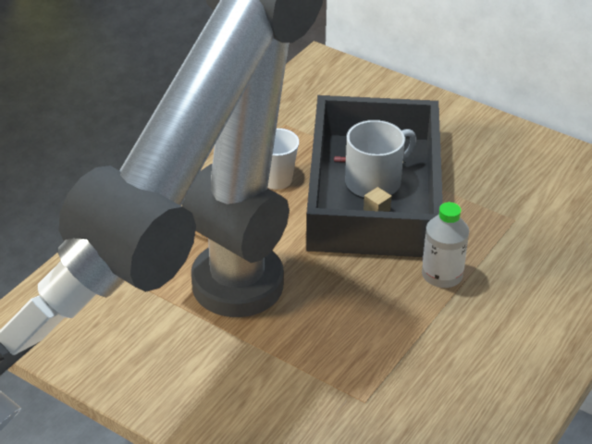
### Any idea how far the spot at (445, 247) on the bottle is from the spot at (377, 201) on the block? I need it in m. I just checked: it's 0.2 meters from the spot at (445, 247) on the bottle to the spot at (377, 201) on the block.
0.2 meters.

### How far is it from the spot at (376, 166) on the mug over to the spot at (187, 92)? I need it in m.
0.6 meters.

